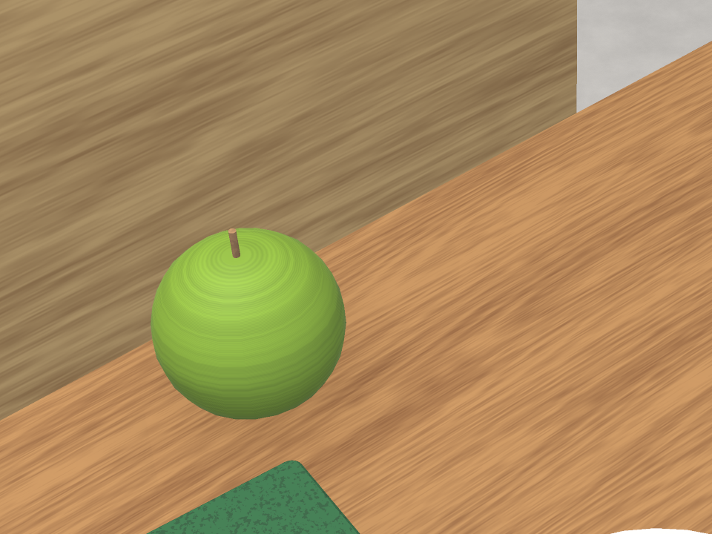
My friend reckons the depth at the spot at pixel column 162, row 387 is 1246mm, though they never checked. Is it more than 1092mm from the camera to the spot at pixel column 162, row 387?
No.
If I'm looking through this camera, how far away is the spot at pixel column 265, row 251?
Estimated at 504mm.
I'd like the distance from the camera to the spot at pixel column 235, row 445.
Approximately 521mm.
